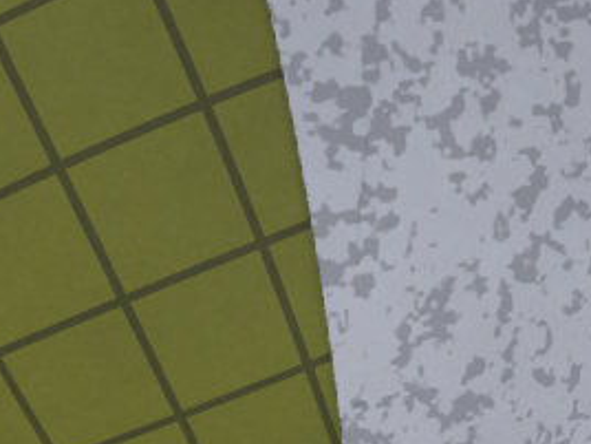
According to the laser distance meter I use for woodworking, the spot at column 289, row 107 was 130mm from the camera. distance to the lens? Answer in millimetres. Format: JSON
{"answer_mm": 130}
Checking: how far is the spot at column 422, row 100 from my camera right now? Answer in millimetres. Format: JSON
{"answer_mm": 134}
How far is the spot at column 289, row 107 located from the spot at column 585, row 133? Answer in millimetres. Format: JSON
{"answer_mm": 64}
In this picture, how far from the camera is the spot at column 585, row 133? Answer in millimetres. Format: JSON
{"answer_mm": 144}
